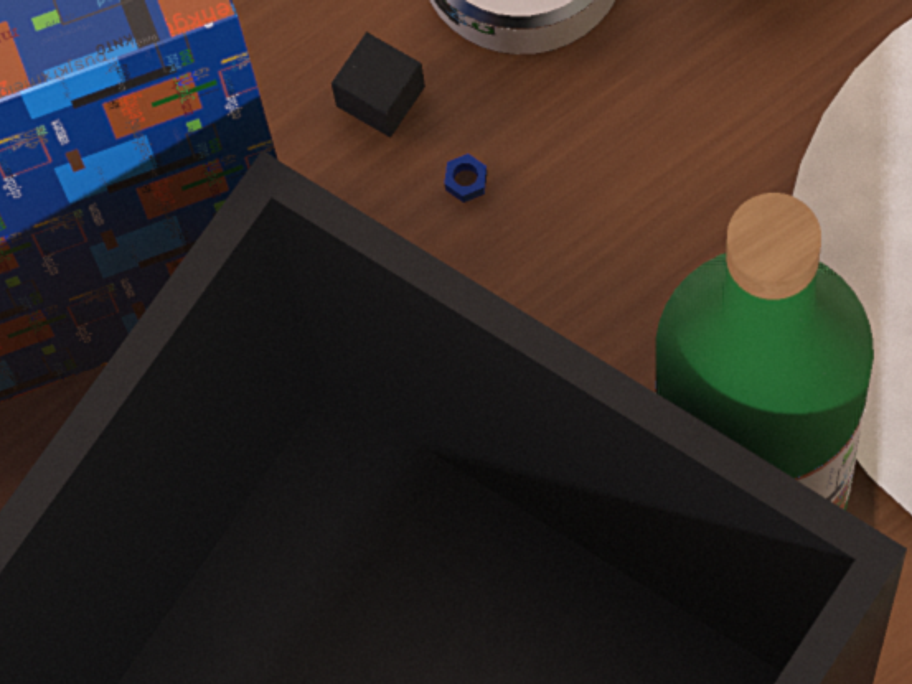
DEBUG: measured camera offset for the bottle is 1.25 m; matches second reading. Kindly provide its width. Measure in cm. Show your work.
Depth = 125.0 cm, as given
Edge pixels: (690, 273), (868, 383)
Span in the image = √((868 − 690)² + (383 − 273)²) = 209 px
Focal length ≈ 3620 px
Physical span = depth × span in the image ÷ focal length = 125.0 × 209 ÷ 3620 = 7.2 cm
